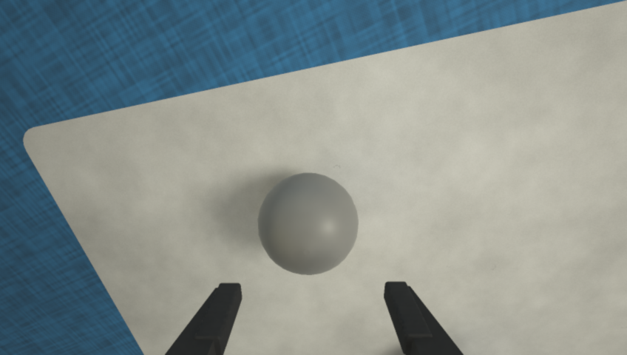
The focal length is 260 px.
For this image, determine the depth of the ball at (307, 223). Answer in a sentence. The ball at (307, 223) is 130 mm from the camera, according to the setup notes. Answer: The distance from the camera to the ball at (307, 223) is 130 mm.
